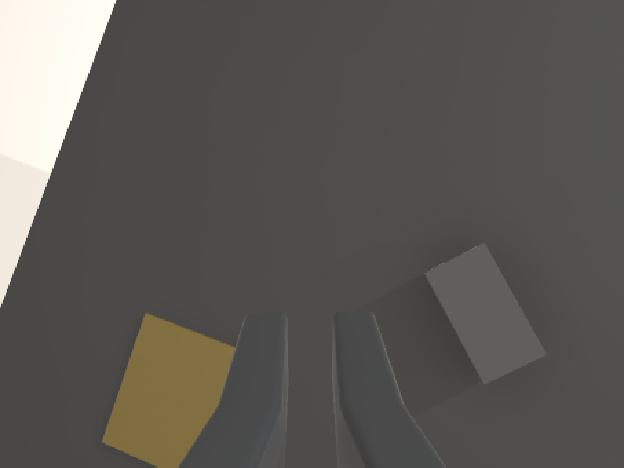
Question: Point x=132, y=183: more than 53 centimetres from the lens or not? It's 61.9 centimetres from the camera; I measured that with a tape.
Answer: Yes

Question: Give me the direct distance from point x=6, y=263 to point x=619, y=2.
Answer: I get 185.7 centimetres.

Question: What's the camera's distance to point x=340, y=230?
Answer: Depth: 57.5 centimetres.

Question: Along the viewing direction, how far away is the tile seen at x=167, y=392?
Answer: Depth: 59.6 centimetres.

